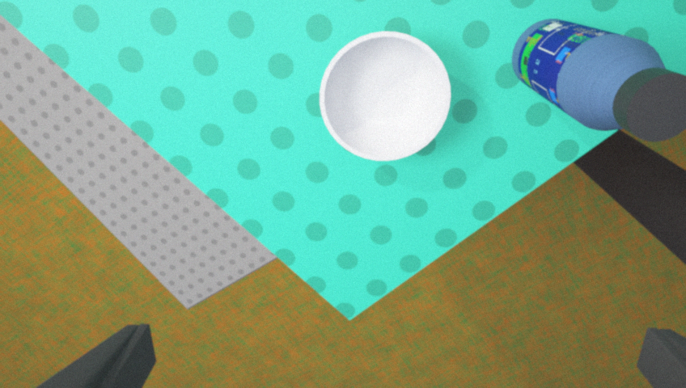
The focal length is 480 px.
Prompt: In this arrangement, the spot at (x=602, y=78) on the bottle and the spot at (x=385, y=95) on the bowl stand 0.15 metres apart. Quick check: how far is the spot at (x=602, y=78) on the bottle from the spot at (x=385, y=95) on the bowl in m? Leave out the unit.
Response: 0.15

